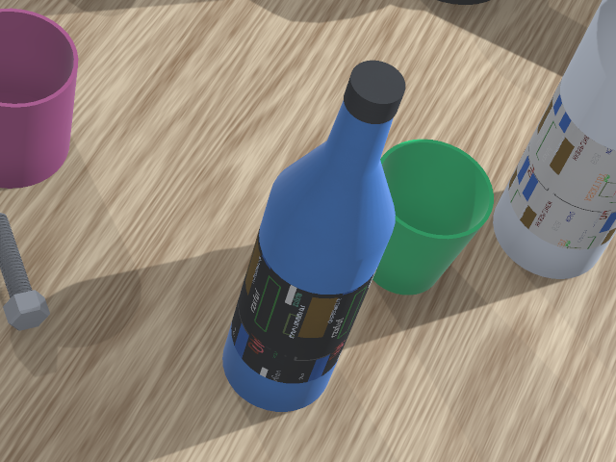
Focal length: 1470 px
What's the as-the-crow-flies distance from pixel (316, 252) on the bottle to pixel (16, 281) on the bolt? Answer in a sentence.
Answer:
It comes to 250 mm.
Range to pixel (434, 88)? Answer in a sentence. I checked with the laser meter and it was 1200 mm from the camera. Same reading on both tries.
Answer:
The camera is 1200 mm from pixel (434, 88).
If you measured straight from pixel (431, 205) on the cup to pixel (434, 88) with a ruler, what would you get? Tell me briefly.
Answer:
Straight line: 153 mm.
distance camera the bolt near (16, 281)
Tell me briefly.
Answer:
997 mm.
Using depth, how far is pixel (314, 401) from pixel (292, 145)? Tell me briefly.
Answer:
Straight line: 223 mm.
